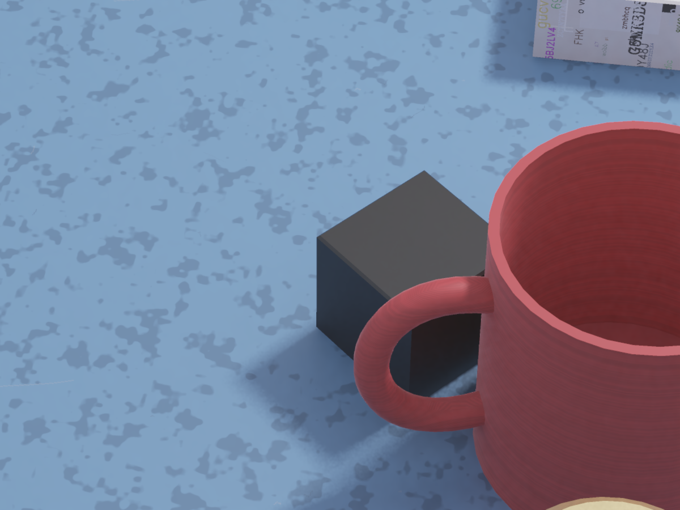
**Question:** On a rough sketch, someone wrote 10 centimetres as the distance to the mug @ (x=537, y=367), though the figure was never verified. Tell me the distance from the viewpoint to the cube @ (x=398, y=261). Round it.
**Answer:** Roughly 72 centimetres

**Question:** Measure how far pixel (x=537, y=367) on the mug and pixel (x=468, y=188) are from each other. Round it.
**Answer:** Roughly 14 centimetres

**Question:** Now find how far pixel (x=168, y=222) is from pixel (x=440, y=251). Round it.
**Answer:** Roughly 10 centimetres

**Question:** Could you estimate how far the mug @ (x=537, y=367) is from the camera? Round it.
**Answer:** Roughly 67 centimetres

